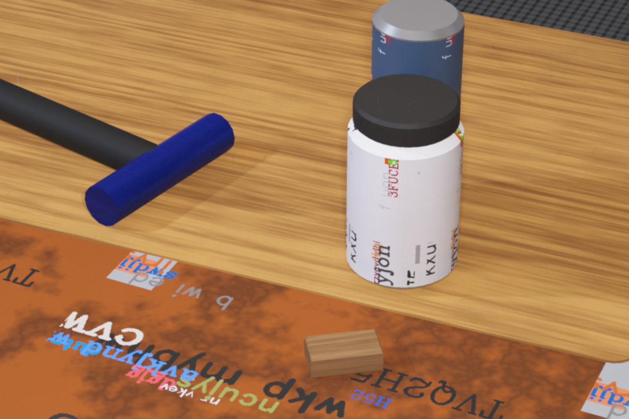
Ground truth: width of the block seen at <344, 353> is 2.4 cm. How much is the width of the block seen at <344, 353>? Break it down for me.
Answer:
Actual size: about 2.4 cm (as stated)
So the width is 2.4 cm.
